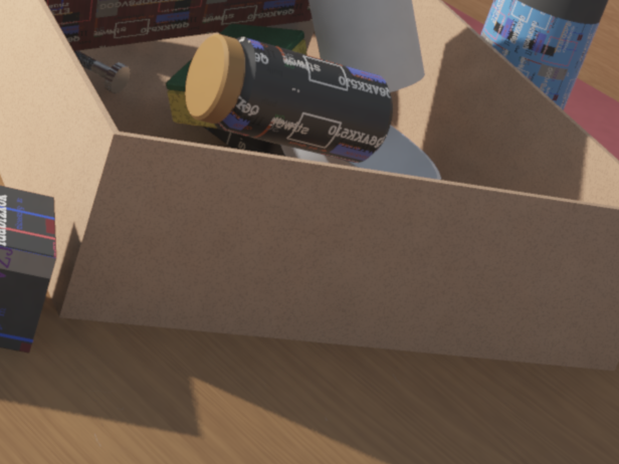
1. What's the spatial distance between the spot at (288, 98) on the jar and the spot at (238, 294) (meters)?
About 0.132 metres apart.
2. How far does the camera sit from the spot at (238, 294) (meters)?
The camera is 0.988 metres from the spot at (238, 294).
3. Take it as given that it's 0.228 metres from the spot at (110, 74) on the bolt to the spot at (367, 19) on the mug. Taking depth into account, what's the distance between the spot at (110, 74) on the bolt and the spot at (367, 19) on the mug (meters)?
I'll go with the given 0.228 metres.
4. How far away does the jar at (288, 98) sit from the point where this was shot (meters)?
It's 1.03 metres away.
